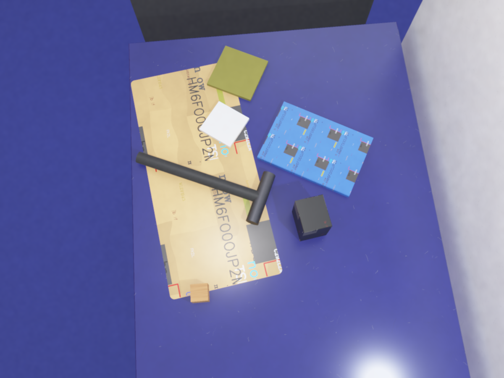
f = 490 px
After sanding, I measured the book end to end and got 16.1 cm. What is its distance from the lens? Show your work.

True size ≈ 16.1 cm (your figure)
Edges: (270, 130), (360, 167)
Apparent size = √((360 - 270)² + (167 - 130)²) = 97 px
Depth = focal length · true size / apparent size = 490 · 16.1 / 97 = 81.3 cm
